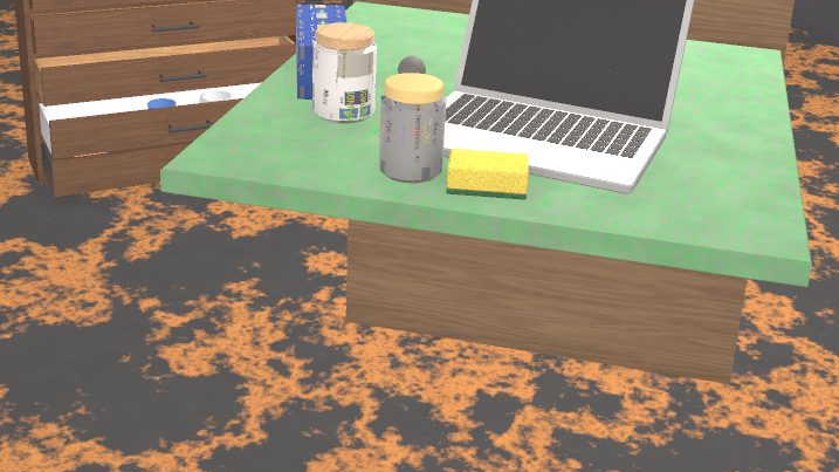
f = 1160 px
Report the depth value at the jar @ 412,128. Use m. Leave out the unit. 1.31
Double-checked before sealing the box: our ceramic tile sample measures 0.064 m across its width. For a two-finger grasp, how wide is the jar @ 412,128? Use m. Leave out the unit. 0.07
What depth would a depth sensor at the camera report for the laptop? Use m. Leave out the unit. 1.56
